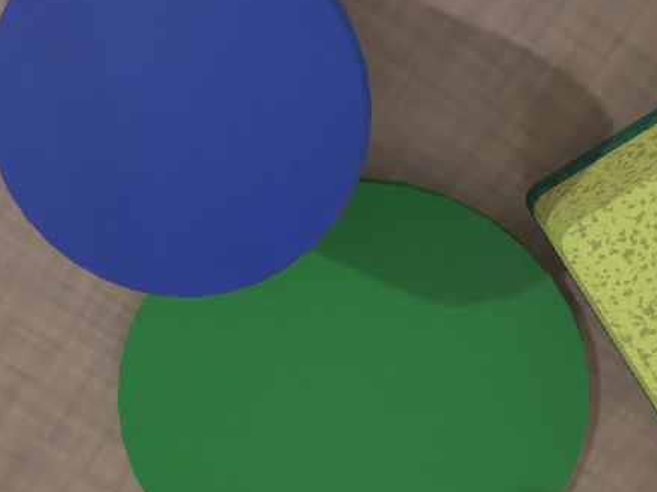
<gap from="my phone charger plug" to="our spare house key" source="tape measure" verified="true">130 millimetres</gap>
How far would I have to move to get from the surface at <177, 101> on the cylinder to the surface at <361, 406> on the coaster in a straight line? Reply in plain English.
Somewhere around 88 millimetres.
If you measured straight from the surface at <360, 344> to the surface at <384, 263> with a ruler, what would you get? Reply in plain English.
It's about 17 millimetres.
